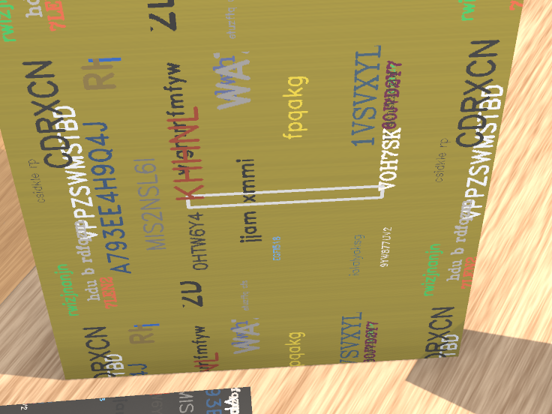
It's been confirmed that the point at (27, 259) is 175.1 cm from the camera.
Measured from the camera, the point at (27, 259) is 175.1 cm away.
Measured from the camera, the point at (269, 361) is 61.8 cm away.
